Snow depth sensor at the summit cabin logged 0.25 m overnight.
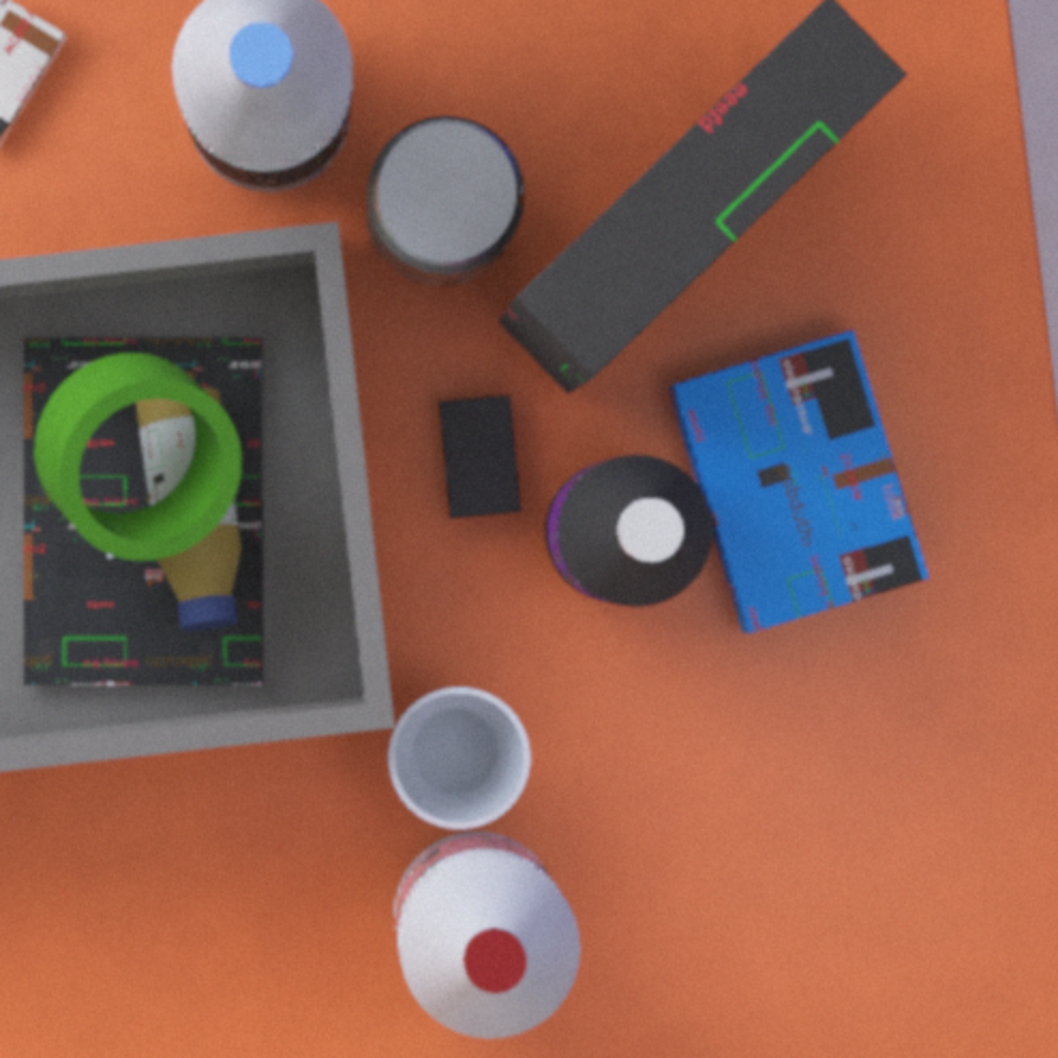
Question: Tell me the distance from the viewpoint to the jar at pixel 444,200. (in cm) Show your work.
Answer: Actual span ~ 7.9 cm
Endpoints: (367, 201), (523, 201)
Span in pixels = 523 - 367 = 156 px
Focal length ~ 5040 px
Depth = focal length * actual span / span in pixels = 5040 * 7.9 / 156 = 255.2 cm
